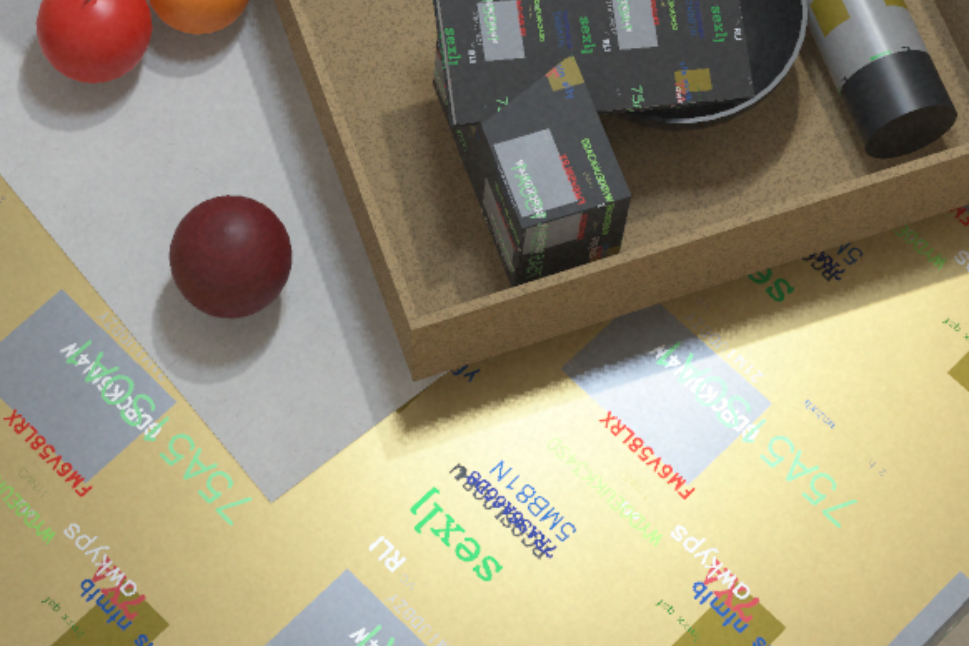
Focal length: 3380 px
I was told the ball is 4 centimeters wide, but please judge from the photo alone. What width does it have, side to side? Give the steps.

Distance ≈ 199.8 cm
Opposite edges: (170, 266), (290, 246)
Size in the image = sqrt((290 - 170)^2 + (266 - 246)^2) = 122 px
True size = distance * size in the image / focal length = 199.8 * 122 / 3380 = 7.2 cm
